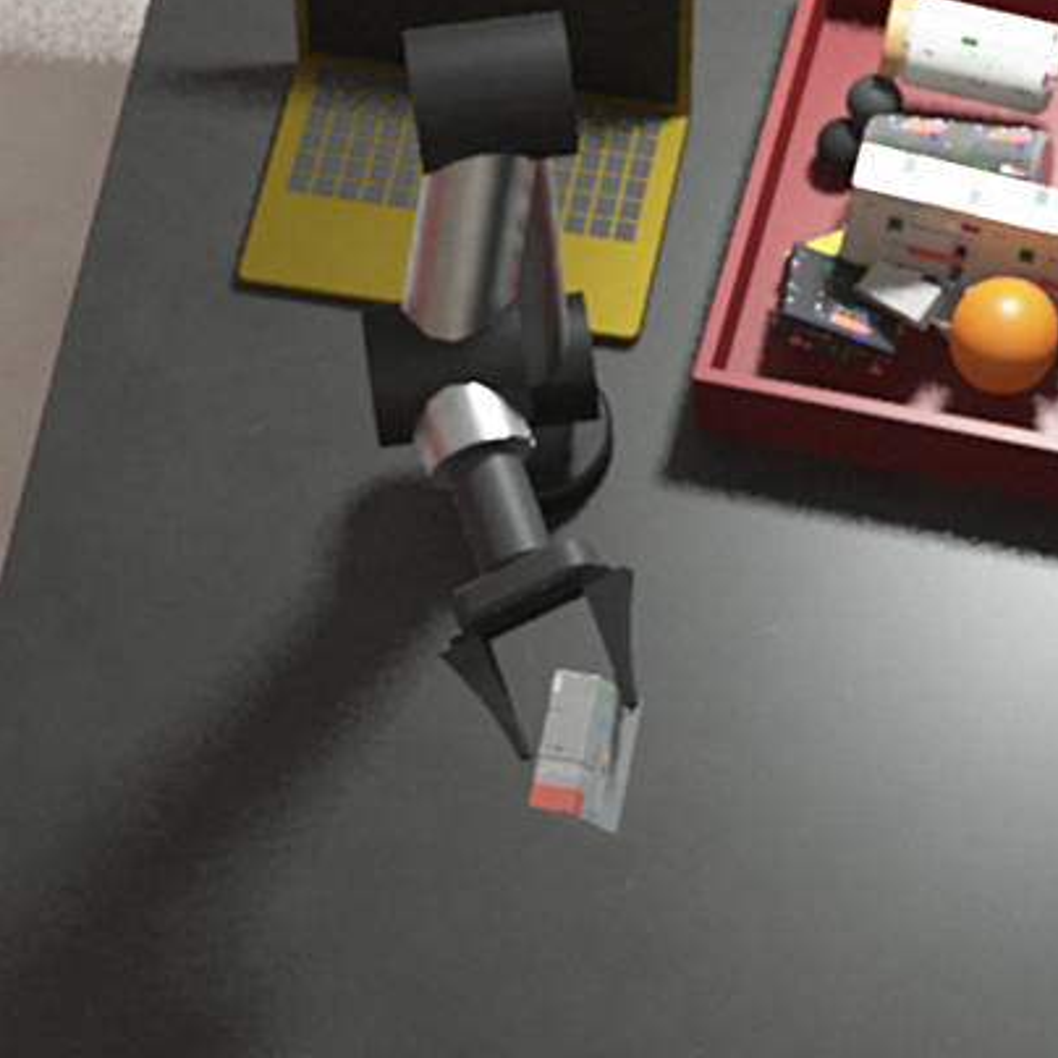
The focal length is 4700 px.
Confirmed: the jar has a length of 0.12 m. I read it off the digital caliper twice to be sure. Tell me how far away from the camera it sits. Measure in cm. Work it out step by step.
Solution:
True size = 12.0 cm (your figure)
Edge pixels: (885, 34), (1056, 73)
Apparent size = sqrt((1056 - 885)**2 + (73 - 34)**2) = 175 px
Distance = focal length * true size / apparent size = 4700 * 12.0 / 175 = 322.3 cm
